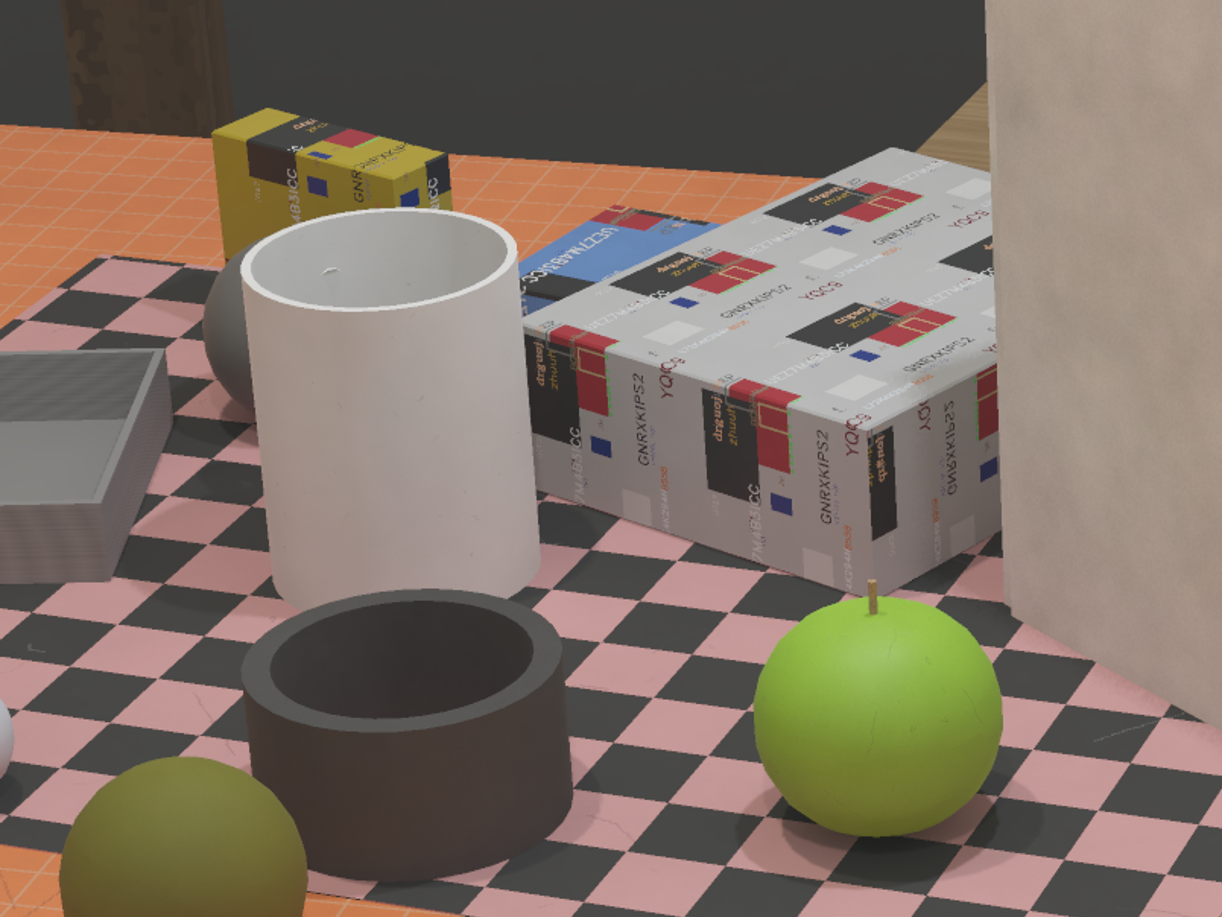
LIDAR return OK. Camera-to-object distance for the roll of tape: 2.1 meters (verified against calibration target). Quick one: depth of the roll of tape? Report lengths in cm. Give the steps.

Distance ≈ 210.0 cm (as stated)
Answer: 210.0 cm
